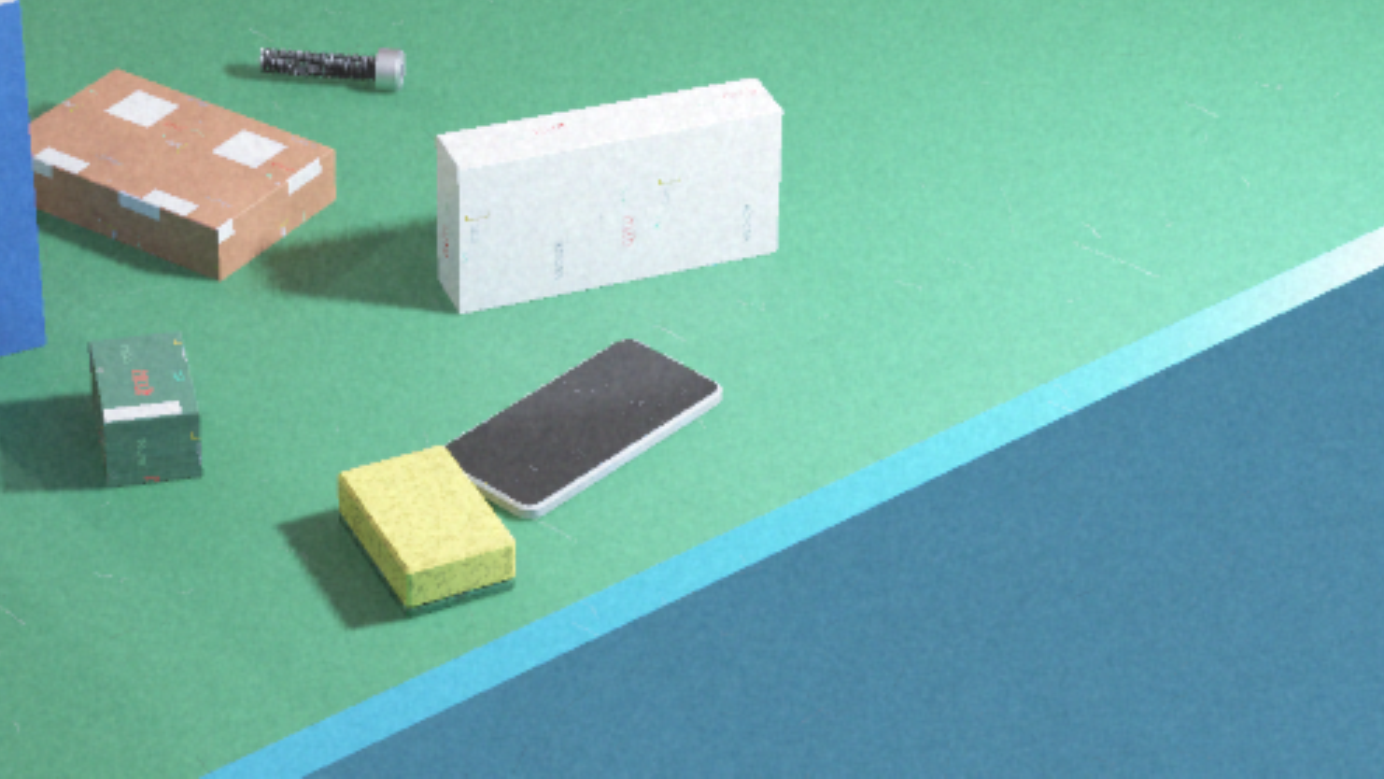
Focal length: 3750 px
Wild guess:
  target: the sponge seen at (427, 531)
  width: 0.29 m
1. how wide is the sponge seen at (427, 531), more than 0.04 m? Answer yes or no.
Yes.
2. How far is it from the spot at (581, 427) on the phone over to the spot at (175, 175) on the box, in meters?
~0.3 m.
